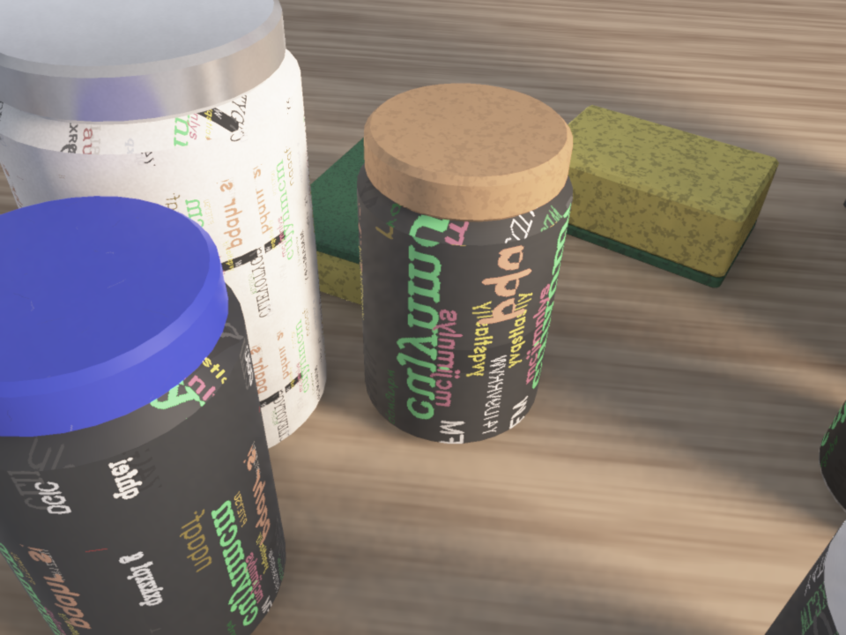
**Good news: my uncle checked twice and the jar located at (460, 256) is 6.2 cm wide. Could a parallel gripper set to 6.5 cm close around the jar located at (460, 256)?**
yes

